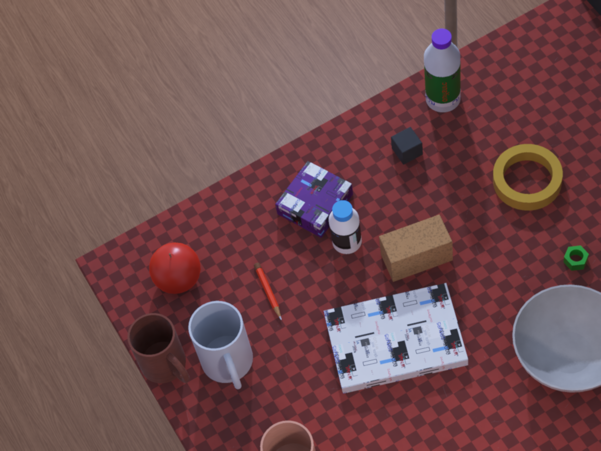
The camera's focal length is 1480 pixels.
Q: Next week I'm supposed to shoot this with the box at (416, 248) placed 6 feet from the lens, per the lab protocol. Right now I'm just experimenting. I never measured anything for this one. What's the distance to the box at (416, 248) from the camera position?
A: 7.2 feet
